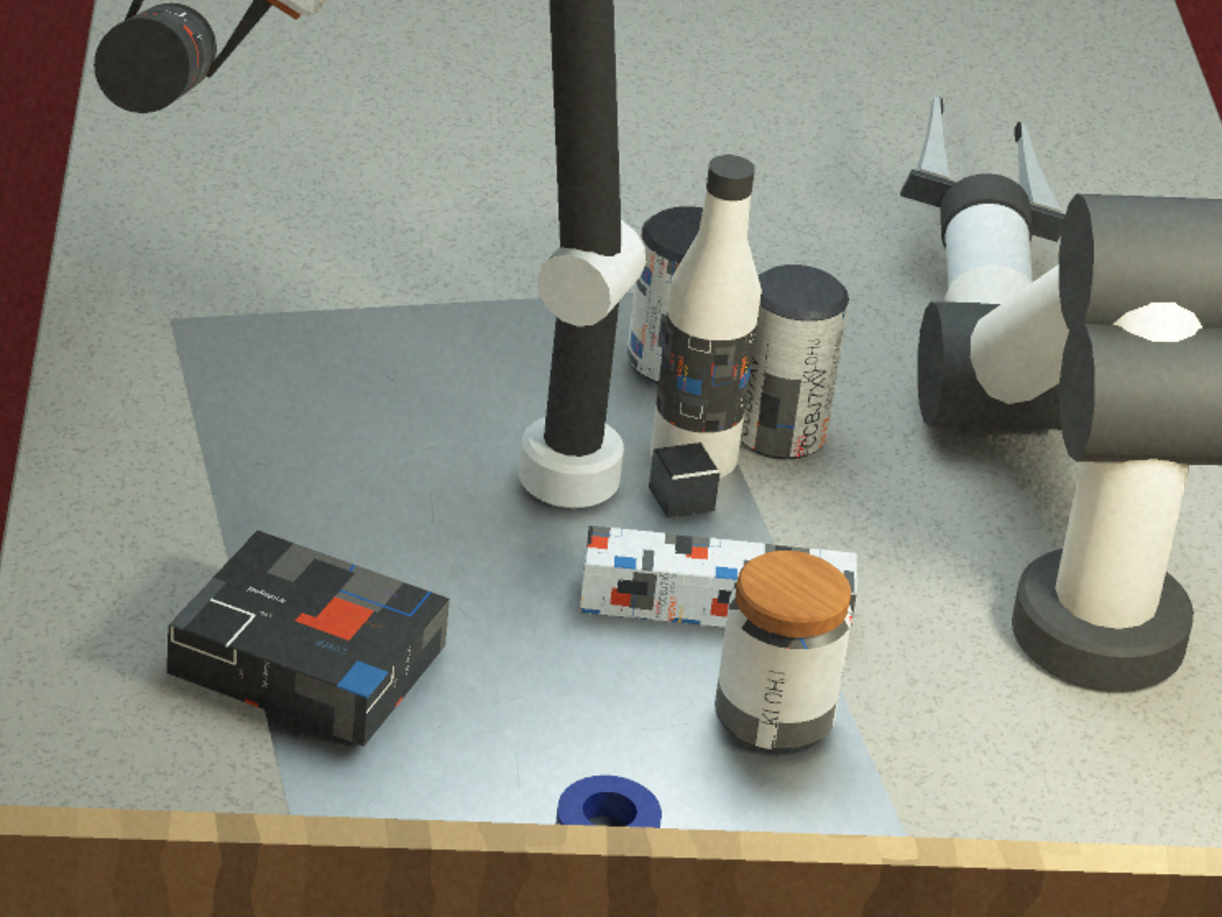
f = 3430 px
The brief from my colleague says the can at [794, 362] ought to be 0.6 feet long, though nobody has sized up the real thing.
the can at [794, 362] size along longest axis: 0.4 feet.
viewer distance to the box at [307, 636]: 6.8 feet.
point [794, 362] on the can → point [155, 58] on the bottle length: 1.6 feet.
